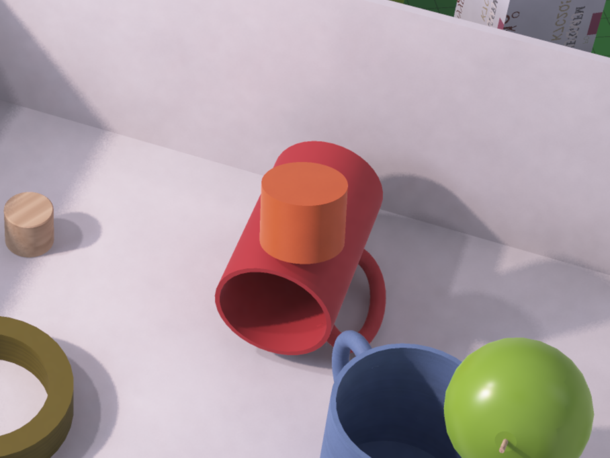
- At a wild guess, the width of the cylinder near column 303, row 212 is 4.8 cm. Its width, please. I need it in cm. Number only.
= 4.7
